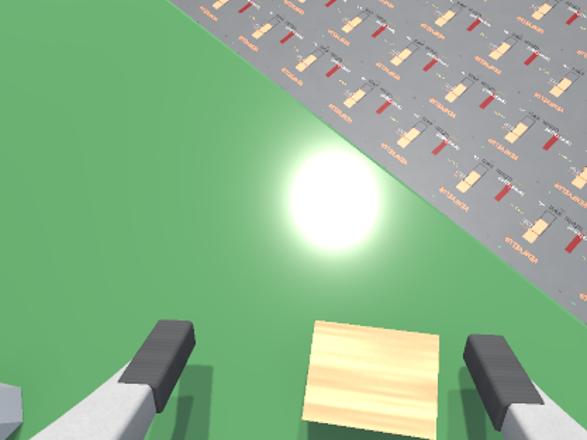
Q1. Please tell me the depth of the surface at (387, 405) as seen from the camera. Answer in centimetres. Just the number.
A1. 10.2

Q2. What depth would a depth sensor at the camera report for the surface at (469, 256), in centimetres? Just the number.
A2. 13.1

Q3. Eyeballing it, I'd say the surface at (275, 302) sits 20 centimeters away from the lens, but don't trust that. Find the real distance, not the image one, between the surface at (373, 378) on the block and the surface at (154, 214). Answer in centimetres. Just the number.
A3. 10.1

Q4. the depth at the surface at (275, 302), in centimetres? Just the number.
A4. 13.3

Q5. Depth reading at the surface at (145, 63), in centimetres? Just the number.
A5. 18.8

